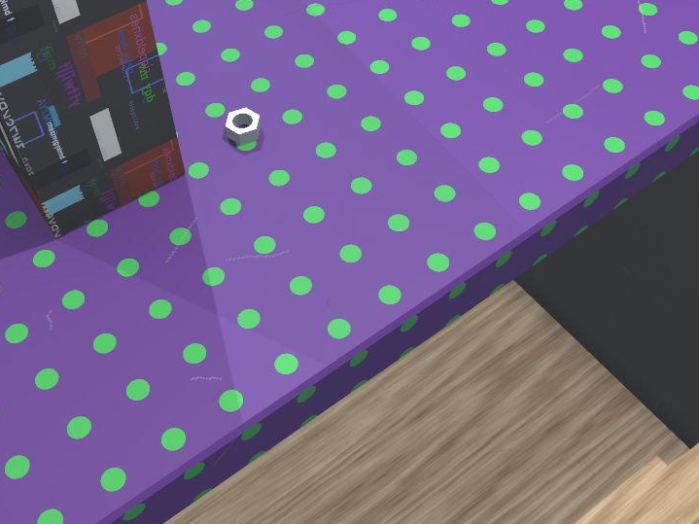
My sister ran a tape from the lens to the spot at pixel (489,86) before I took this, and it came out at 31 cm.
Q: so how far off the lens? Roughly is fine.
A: 31 cm.
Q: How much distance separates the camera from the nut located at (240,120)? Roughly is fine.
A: 30 cm.
